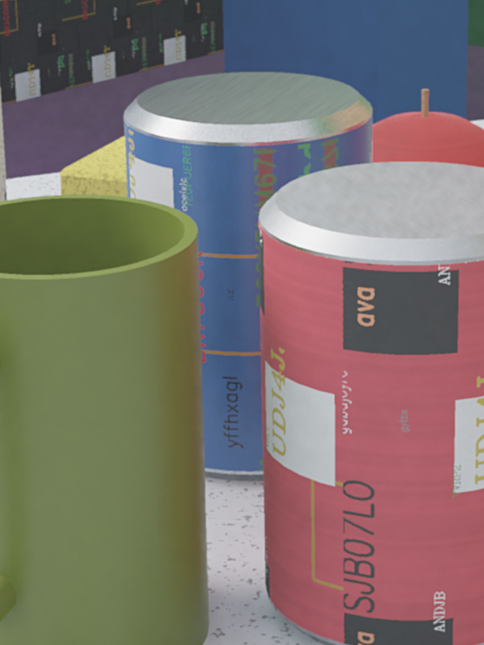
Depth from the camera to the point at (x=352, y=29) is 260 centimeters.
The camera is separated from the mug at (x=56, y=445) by 43 centimeters.
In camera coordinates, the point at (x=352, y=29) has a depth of 260 centimeters.
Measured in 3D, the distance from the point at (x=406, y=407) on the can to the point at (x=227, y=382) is 11.6 centimeters.
